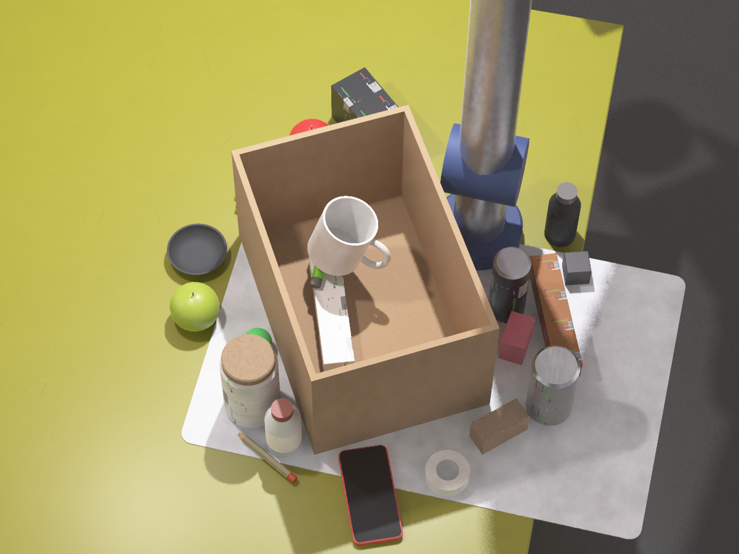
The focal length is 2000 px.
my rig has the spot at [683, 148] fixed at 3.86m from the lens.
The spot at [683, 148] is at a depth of 3.86m.
